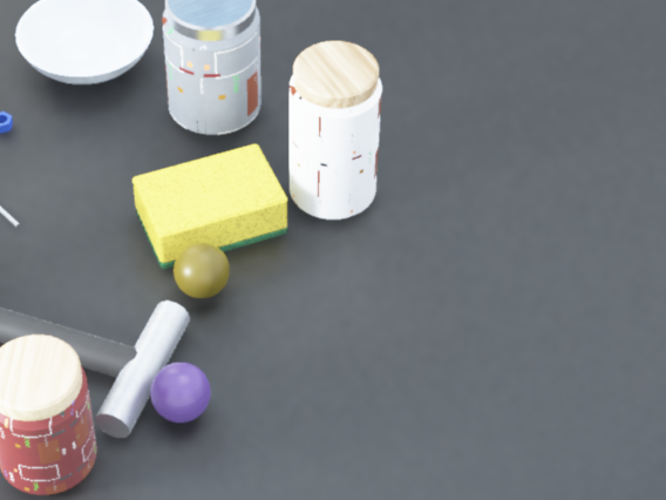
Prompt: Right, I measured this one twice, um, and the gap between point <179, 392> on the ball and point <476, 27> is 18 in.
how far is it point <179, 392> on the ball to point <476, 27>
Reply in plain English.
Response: From what you told me, 18 in.

